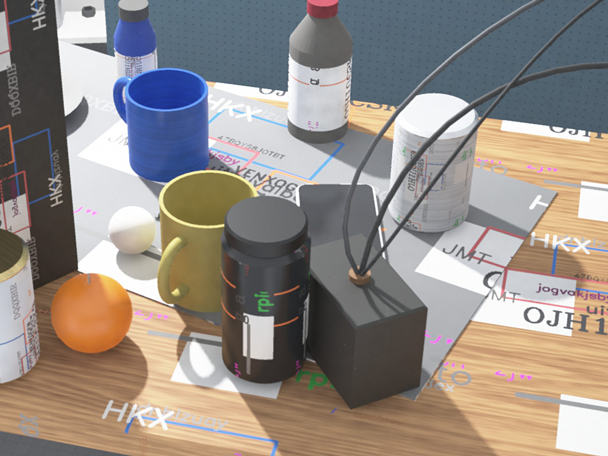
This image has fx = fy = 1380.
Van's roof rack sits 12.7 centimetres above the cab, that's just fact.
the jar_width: 6.7 centimetres
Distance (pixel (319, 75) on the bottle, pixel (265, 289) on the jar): 36.2 centimetres
